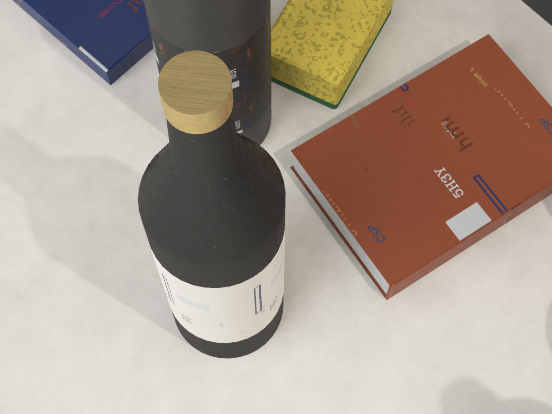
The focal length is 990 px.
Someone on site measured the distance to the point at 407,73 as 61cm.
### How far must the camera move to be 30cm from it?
31cm

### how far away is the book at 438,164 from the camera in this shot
56cm

